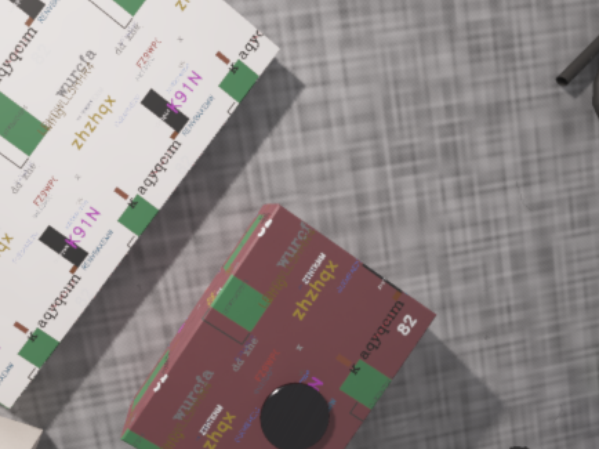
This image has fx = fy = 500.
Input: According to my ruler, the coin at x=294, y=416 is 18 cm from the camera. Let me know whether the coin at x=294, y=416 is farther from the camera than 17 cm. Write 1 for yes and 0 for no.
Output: 1
